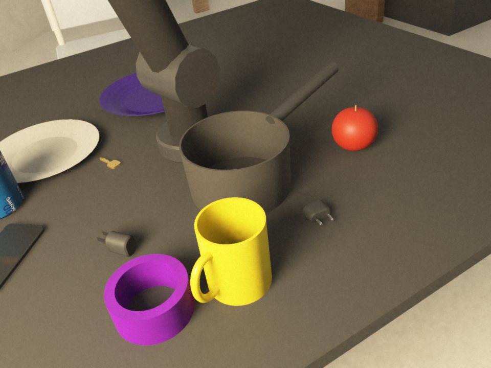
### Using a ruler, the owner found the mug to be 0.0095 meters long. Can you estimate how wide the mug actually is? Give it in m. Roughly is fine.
Roughly 0.08 meters

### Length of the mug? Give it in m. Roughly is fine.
Roughly 0.13 meters. The 0.0095 meters figure must have the wrong number or unit.

